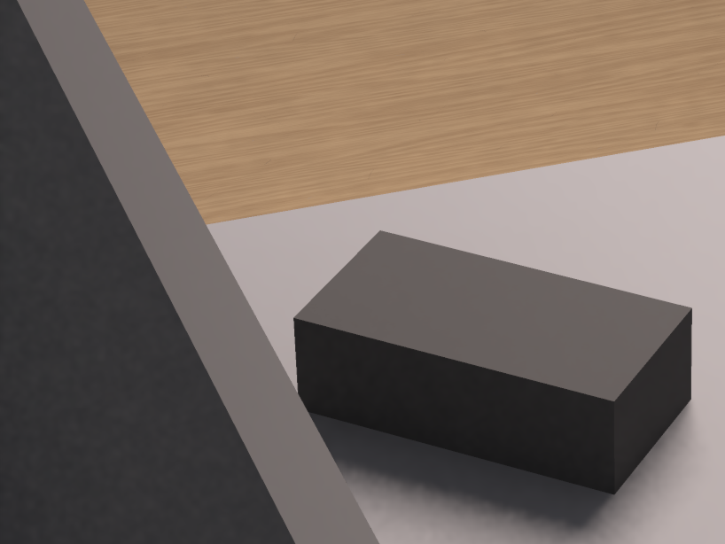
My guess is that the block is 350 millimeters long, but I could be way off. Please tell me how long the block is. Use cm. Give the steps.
Depth ≈ 76.5 cm
Endpoints: (299, 312), (683, 408)
Span in pixels = √((683 - 299)² + (408 - 312)²) = 396 px
Focal length ≈ 3770 px
Real span = depth × span in pixels / focal length = 76.5 × 396 / 3770 = 8.0 cm
